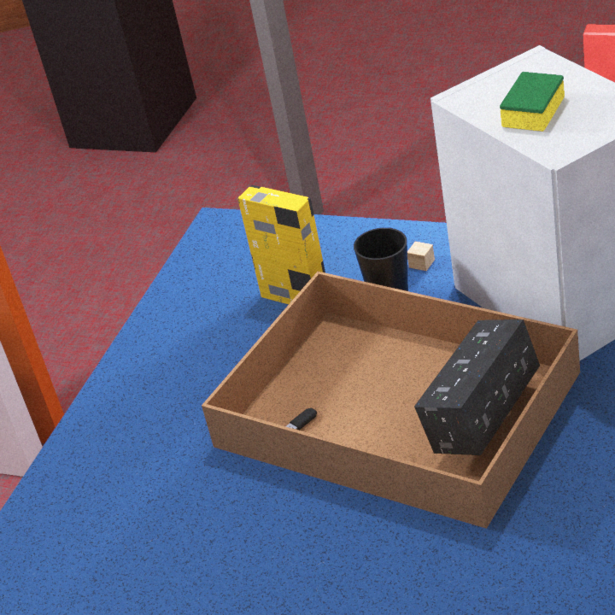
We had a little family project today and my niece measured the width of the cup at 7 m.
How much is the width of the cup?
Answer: About 7cm, going by the photo. Is 7 m a typo?
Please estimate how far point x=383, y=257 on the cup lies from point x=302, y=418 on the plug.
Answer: 30cm
